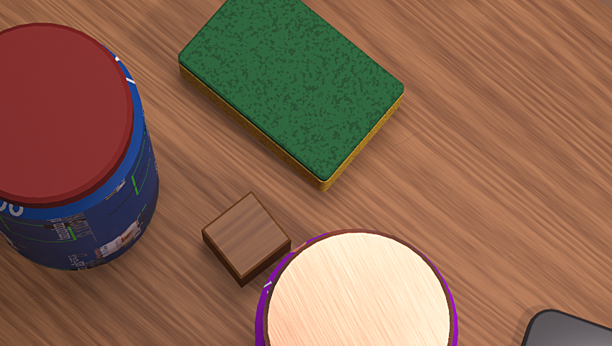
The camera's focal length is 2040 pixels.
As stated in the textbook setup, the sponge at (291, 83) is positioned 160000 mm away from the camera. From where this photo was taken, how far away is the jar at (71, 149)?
801 mm
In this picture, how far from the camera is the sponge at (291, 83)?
Roughly 935 mm. The 160000 mm figure must have the wrong number or unit.
